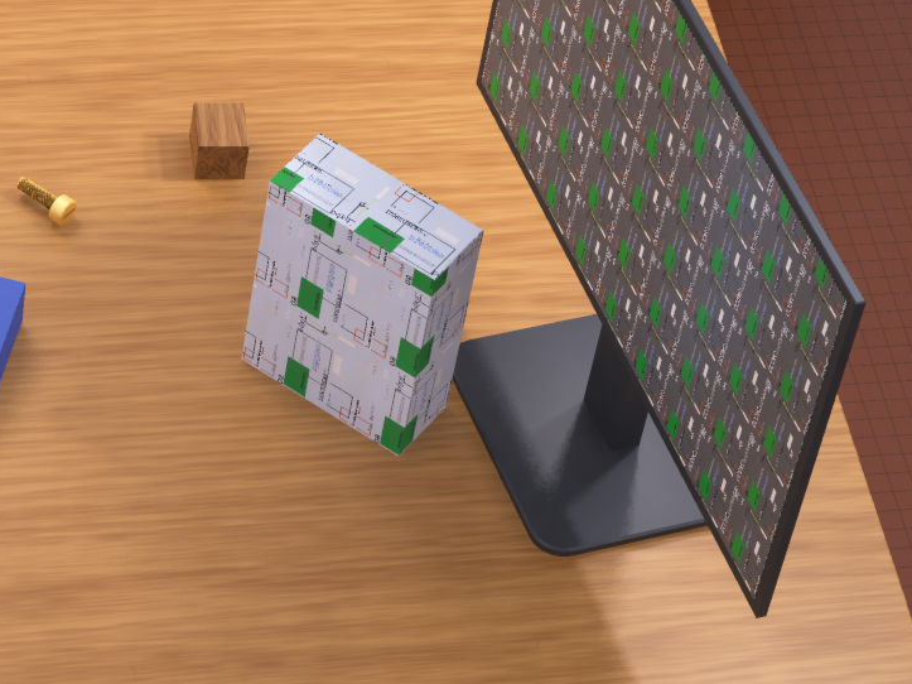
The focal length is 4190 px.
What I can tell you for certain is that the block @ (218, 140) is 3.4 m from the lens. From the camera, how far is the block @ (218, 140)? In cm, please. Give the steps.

Distance from the camera: about 340.0 cm (as stated)
Answer: 340.0 cm
